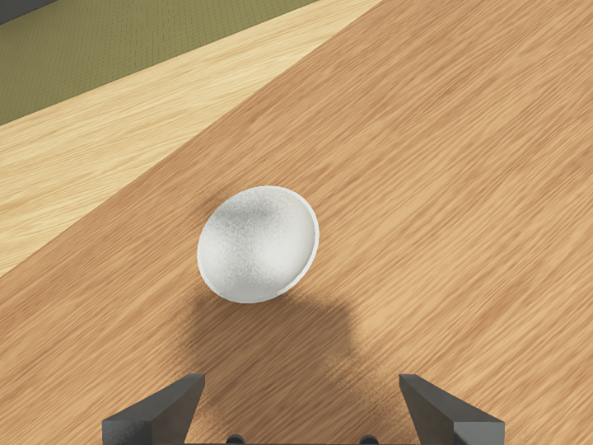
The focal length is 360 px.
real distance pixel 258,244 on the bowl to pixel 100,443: 18.5cm.
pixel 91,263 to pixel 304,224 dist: 21.2cm.
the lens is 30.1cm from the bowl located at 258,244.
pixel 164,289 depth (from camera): 30.8cm.
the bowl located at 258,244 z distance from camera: 30.1cm.
